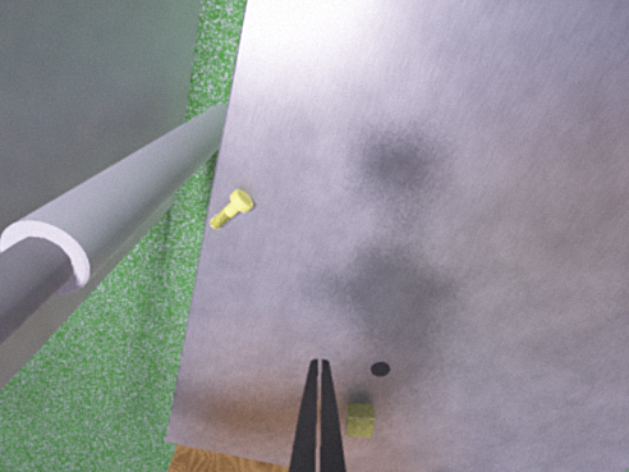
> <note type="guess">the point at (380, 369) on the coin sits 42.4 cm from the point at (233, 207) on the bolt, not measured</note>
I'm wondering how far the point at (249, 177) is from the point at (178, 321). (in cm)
123
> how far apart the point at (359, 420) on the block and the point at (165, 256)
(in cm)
100.5
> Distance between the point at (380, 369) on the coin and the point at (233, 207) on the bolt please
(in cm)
27.9
